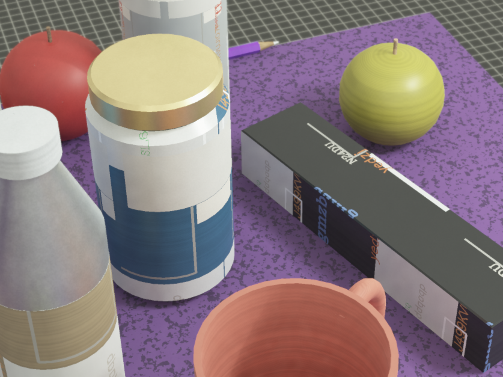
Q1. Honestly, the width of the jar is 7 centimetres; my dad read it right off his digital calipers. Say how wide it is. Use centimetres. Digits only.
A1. 7

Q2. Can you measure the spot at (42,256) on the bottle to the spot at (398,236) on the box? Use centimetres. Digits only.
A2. 21.9

